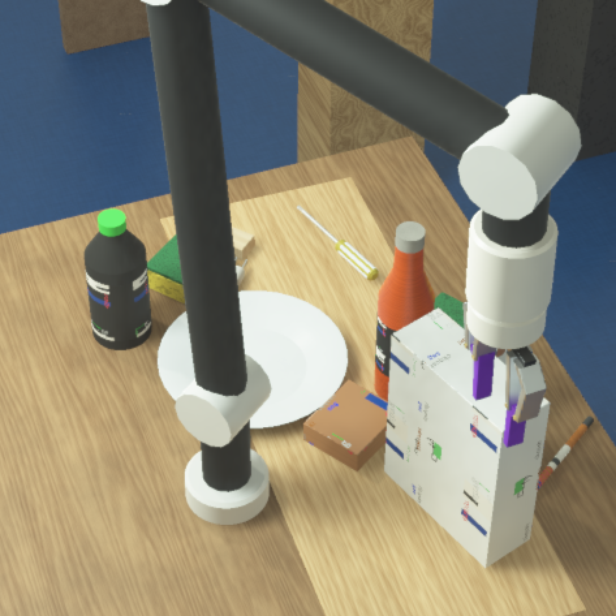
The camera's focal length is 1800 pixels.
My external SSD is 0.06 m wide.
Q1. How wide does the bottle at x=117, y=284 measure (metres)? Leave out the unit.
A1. 0.07

